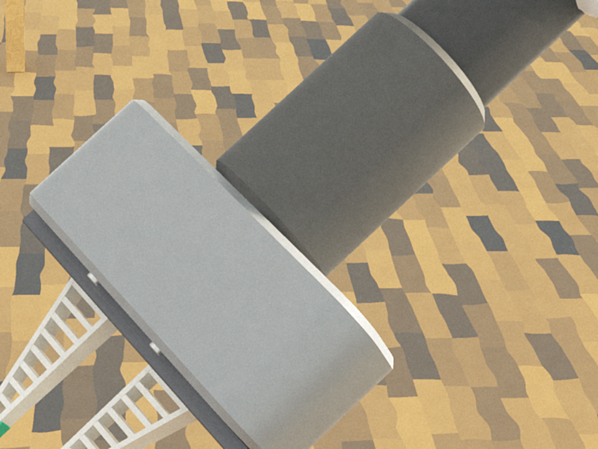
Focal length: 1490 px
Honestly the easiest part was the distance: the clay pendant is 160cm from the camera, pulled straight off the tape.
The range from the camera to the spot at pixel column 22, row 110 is 356.1cm.
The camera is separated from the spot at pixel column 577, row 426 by 246cm.
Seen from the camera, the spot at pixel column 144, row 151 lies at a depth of 47.9cm.
